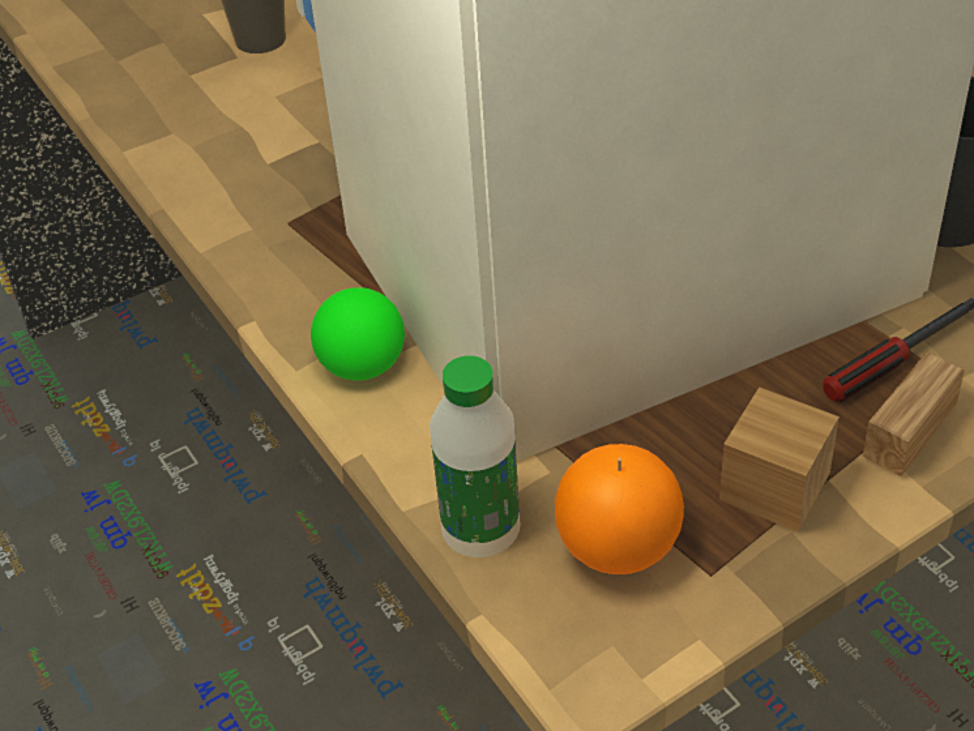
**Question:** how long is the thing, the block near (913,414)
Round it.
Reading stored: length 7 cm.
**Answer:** 7 cm.

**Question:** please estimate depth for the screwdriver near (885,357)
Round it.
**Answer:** 84 cm.

